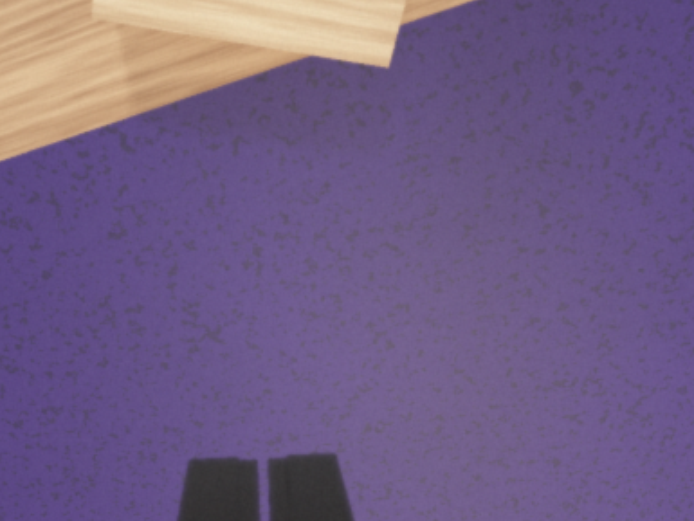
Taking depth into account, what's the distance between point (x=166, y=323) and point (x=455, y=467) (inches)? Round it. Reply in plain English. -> A string stretched from point (x=166, y=323) to point (x=455, y=467) would measure 5 inches.
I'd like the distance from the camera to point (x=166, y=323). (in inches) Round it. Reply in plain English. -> The range from the camera to point (x=166, y=323) is 11 inches.
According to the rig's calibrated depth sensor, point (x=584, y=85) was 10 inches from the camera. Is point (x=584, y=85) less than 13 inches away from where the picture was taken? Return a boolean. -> True
